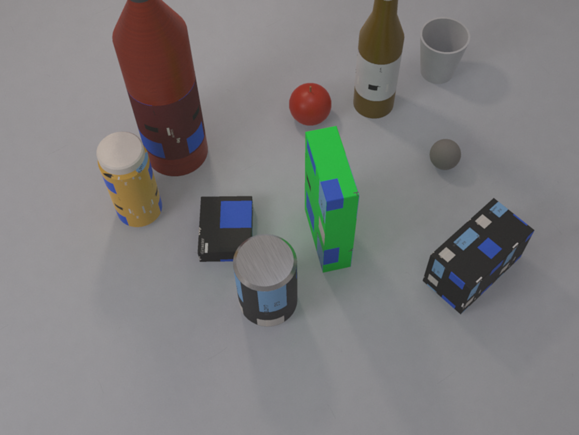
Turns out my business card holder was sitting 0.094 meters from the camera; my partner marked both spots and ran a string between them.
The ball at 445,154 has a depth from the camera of 1.048 meters.
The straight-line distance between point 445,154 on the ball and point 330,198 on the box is 0.263 meters.
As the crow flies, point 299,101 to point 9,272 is 0.451 meters.
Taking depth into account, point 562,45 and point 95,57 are 0.722 meters apart.
